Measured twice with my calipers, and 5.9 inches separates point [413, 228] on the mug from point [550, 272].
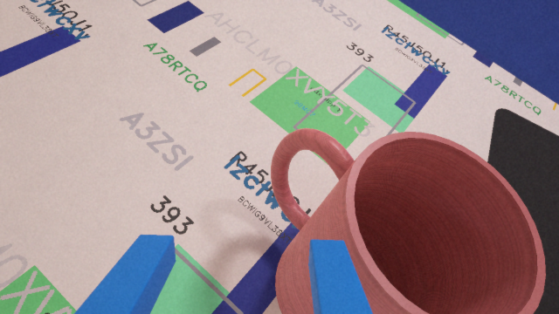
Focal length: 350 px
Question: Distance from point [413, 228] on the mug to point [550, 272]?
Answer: 5.9 inches

